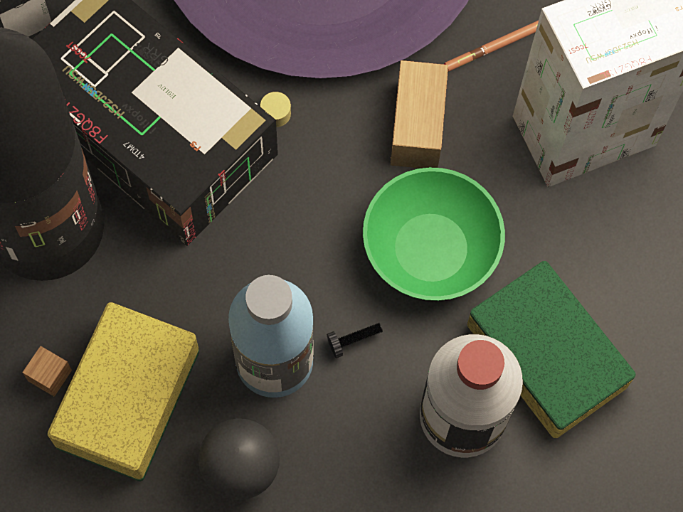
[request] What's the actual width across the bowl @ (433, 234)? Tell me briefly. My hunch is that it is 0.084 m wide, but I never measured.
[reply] 0.103 m, roughly.
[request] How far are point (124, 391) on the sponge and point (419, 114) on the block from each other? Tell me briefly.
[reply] Estimated: 0.301 m.
